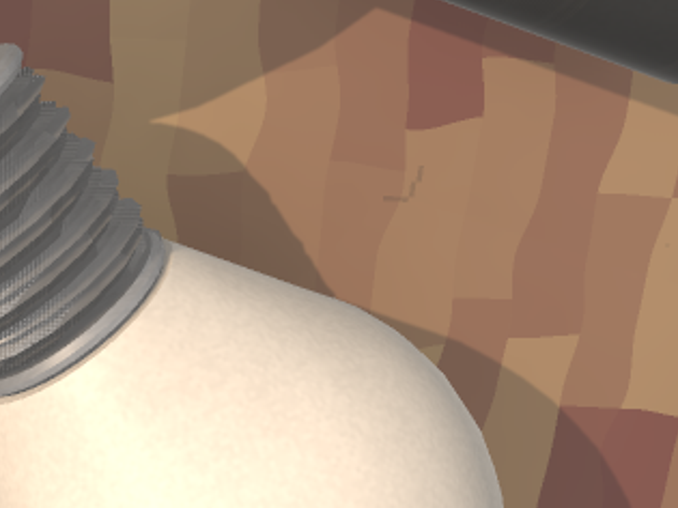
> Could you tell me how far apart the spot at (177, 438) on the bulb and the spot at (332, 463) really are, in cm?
approx. 1.5 centimeters
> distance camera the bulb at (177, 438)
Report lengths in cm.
approx. 10.8 centimeters
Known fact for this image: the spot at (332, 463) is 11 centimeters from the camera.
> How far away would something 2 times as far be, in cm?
22 centimeters
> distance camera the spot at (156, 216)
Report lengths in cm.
approx. 14.9 centimeters
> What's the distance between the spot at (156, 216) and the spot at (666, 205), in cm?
approx. 6.8 centimeters
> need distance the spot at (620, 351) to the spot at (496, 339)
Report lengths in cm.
approx. 1.8 centimeters
